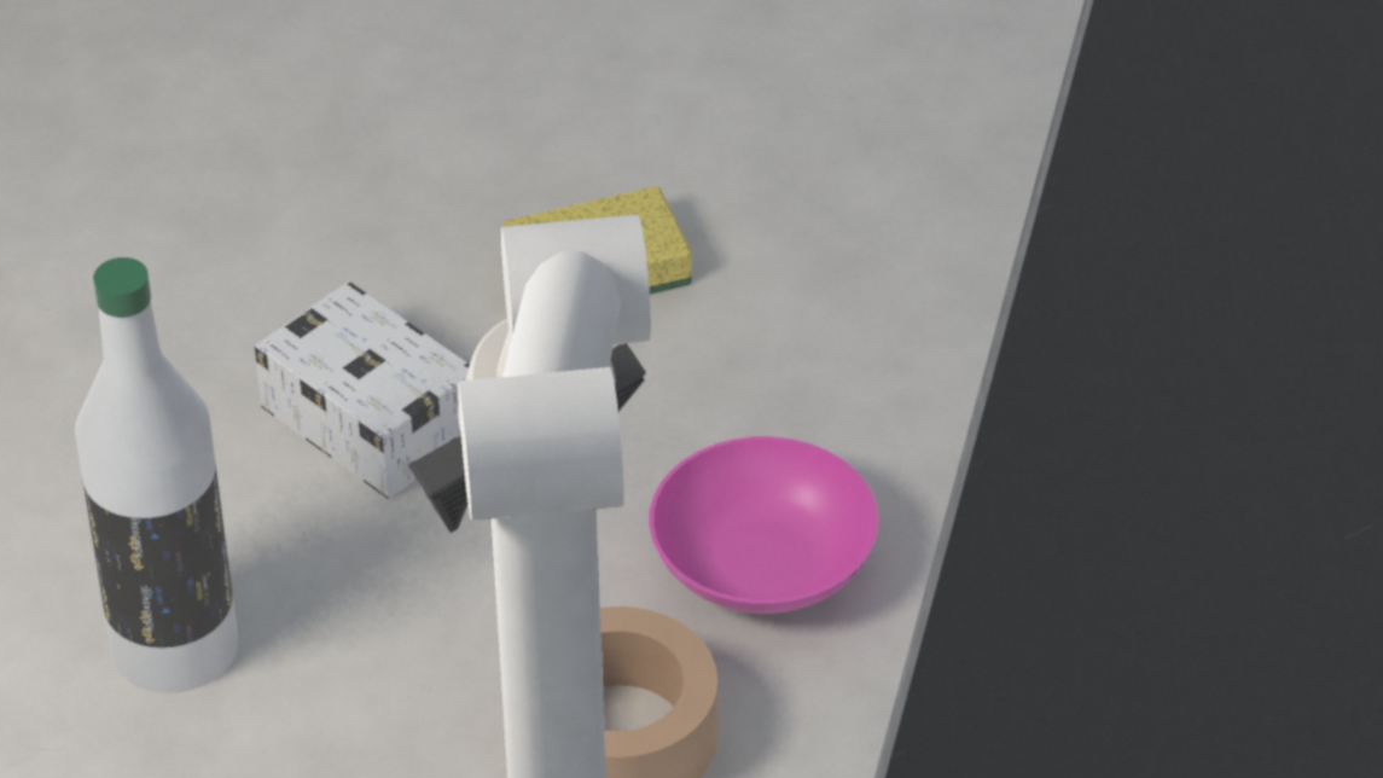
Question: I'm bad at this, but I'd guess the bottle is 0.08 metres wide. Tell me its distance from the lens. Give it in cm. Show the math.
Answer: Actual span ≈ 7.4 cm
Opposite edges: (84, 483), (216, 465)
Apparent span = √((216 − 84)² + (483 − 465)²) = 133 px
Focal length ≈ 4220 px
Depth = focal length × actual span ÷ apparent span = 4220 × 7.4 ÷ 133 = 234.8 cm
